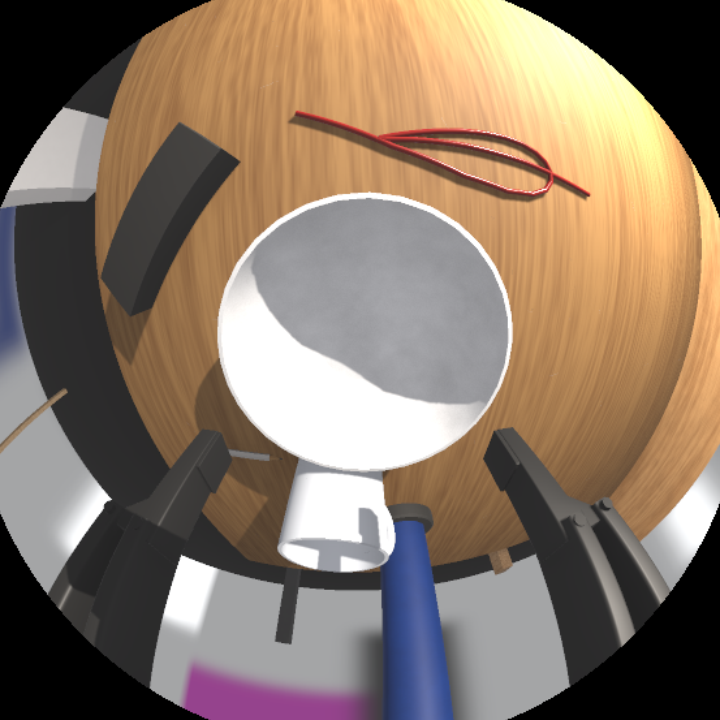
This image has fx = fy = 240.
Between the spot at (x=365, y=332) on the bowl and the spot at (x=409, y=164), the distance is 12.8 cm.
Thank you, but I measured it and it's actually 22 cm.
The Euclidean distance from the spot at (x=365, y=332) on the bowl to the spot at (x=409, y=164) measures 22 cm.
